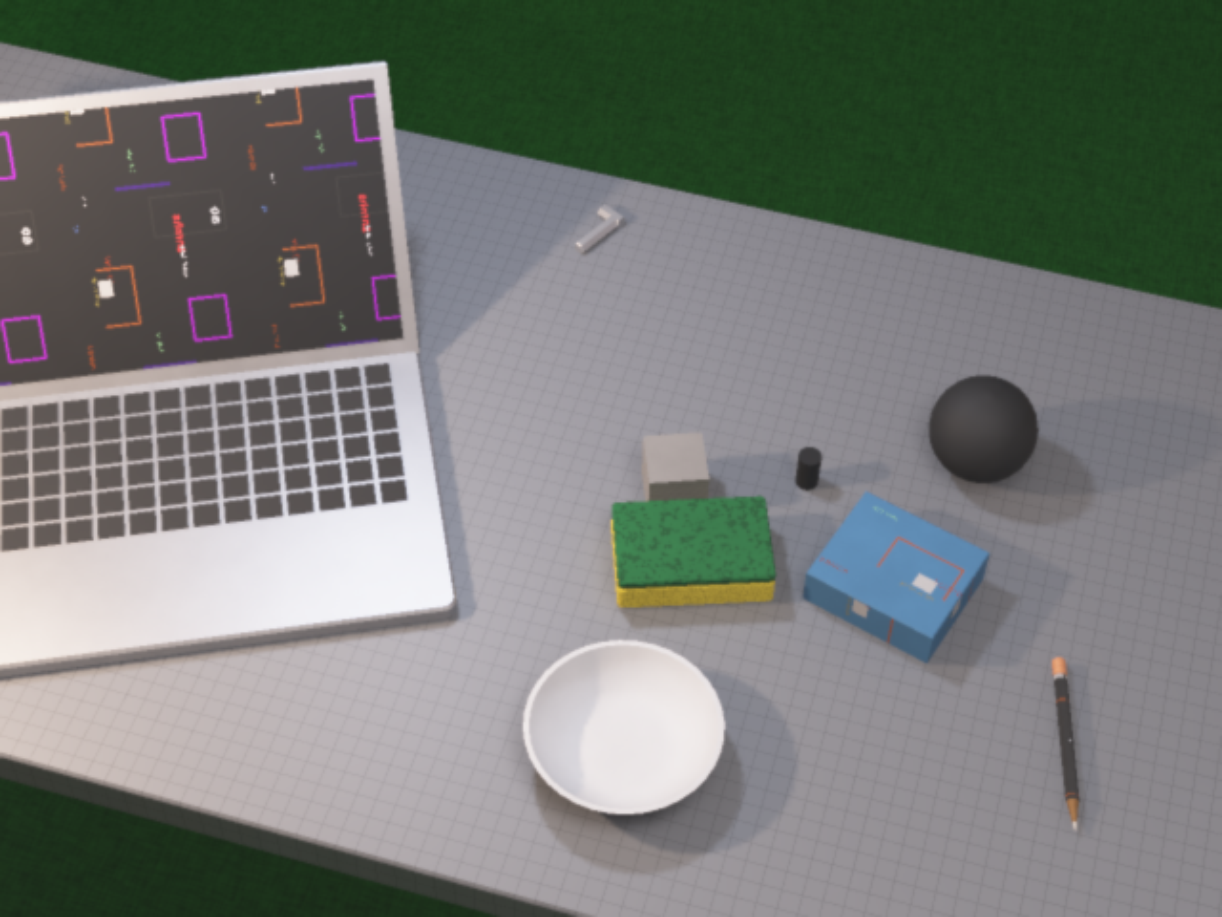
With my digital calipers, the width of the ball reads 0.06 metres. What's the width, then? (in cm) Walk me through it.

True size = 6.0 cm (given)
Answer: 6.0 cm
